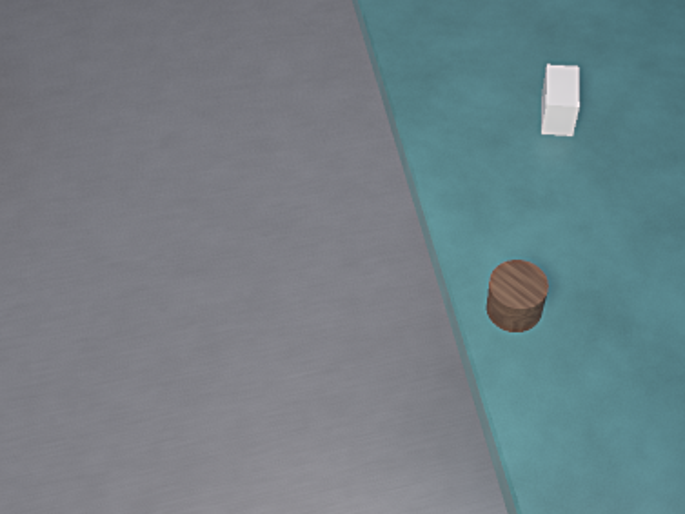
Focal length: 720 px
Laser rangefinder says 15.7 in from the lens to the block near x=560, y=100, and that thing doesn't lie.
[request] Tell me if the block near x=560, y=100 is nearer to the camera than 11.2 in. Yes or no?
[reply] no
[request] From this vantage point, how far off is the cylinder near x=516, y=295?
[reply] 12.9 in
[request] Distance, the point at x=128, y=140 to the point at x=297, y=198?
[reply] 12.1 in
